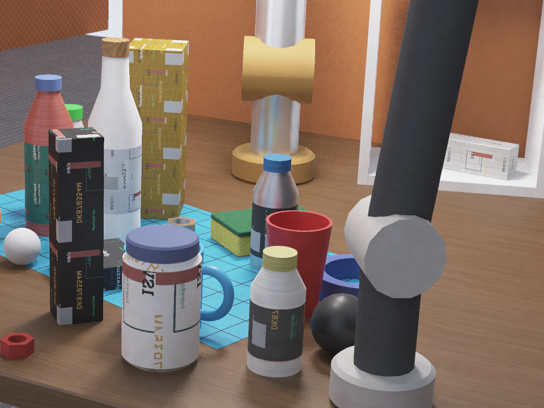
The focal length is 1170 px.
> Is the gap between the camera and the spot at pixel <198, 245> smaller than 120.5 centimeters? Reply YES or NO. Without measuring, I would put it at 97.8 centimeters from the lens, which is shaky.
YES
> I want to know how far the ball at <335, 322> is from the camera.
103.8 centimeters.
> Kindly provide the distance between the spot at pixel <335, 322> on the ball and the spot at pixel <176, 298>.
The distance is about 14.7 centimeters.
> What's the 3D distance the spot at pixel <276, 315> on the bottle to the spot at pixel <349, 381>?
9.3 centimeters or so.
